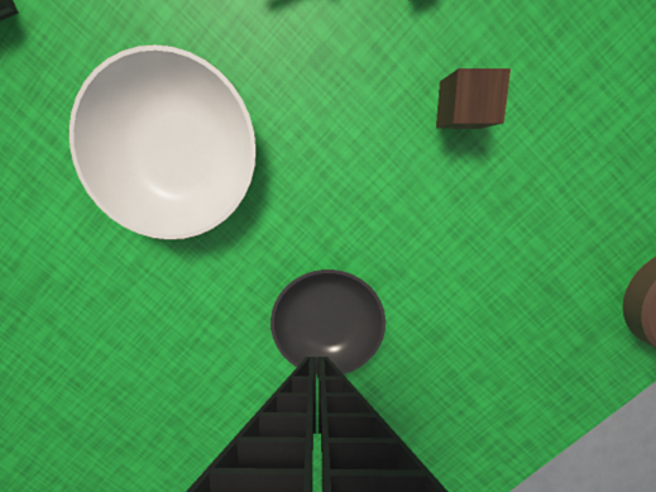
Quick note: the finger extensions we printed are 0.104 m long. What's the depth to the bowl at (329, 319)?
0.293 m
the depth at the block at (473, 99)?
0.227 m
